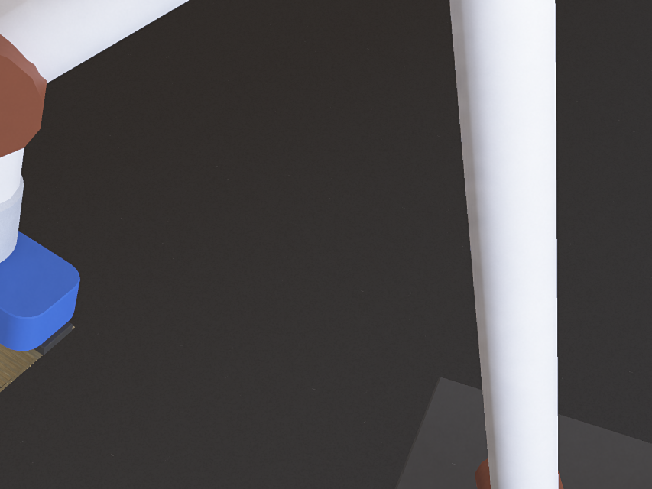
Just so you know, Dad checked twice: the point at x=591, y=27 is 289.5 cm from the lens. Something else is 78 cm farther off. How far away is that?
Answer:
That would be 367.5 cm.
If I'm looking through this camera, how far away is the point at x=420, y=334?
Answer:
210.9 cm from the camera.
